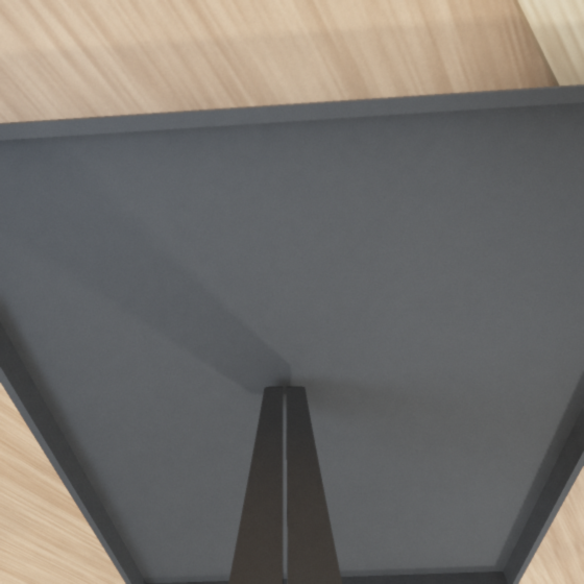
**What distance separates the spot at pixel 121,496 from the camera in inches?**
6.2 inches

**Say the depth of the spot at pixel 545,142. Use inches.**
3.4 inches

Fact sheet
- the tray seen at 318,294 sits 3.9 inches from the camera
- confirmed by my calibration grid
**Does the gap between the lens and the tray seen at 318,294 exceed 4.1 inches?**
no

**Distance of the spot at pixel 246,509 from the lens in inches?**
3 inches

